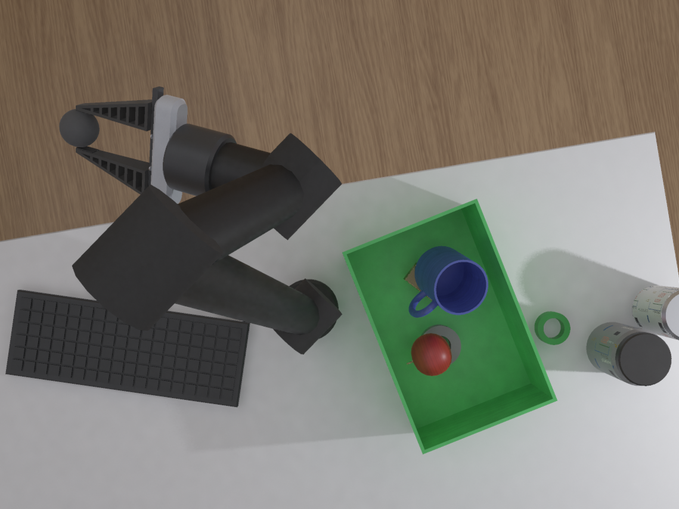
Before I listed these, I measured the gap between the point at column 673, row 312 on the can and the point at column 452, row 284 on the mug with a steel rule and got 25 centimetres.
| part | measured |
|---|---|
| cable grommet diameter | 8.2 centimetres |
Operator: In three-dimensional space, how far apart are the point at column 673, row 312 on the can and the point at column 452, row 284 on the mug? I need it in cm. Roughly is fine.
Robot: 25 centimetres
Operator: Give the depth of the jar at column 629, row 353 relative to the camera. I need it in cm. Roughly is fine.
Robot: 80 centimetres
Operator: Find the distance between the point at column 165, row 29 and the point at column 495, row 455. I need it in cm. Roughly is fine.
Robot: 120 centimetres
